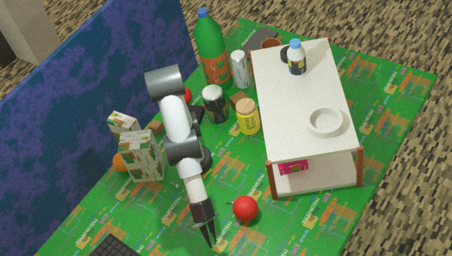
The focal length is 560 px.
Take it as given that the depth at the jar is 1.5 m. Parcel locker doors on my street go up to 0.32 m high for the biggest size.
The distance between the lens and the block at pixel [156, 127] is 1.6 m.
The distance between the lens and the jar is 1.5 m.
